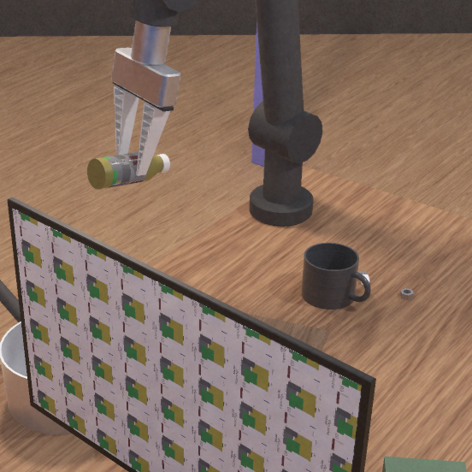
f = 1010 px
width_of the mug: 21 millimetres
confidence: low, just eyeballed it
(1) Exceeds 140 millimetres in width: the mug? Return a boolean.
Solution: false
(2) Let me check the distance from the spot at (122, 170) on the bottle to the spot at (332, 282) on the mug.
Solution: 382 millimetres
